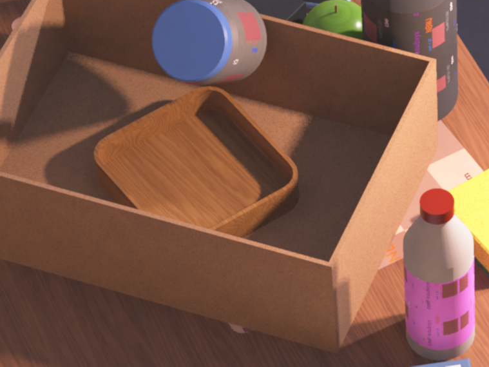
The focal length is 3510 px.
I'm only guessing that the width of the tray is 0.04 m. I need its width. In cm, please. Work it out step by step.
Distance from the camera: about 322.1 cm
Endpoints: (134, 208), (268, 136)
Span in the image = sqrt((268 - 134)^2 + (208 - 136)^2) = 152 px
Physical span = distance from the camera * span in the image / focal length = 322.1 * 152 / 3510 = 13.9 cm
